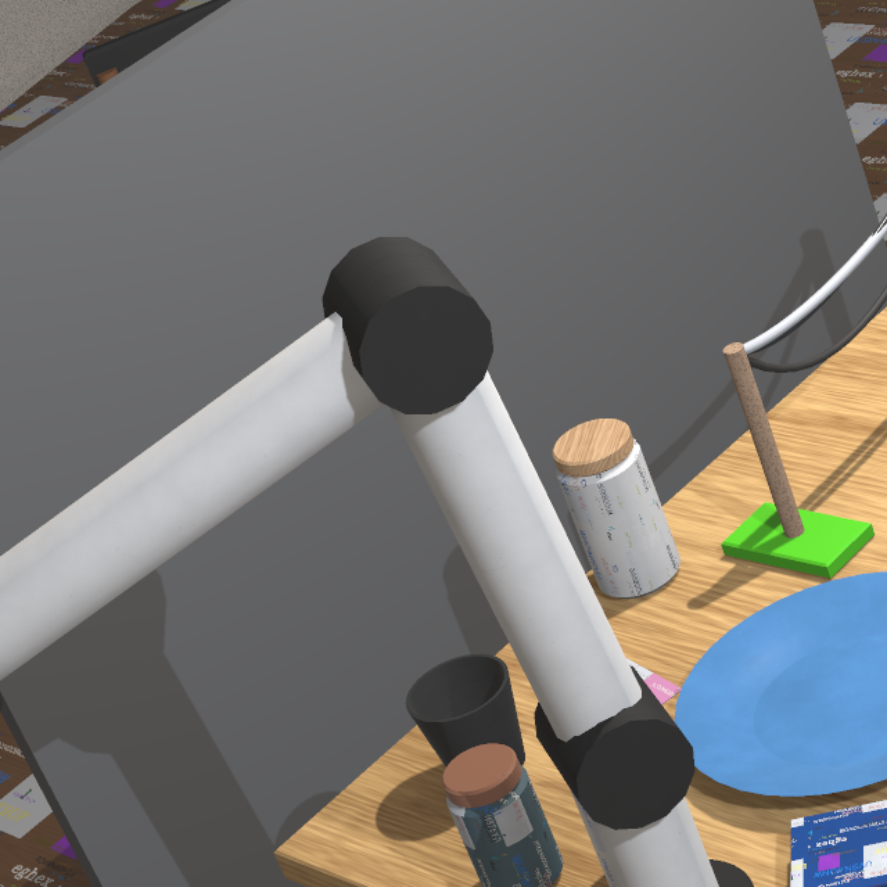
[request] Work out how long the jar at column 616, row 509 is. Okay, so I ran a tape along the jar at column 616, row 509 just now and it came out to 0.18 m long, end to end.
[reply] 0.18 m
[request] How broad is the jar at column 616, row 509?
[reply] 0.08 m
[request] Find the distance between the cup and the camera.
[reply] 2.64 m
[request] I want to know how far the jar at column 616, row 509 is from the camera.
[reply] 2.74 m
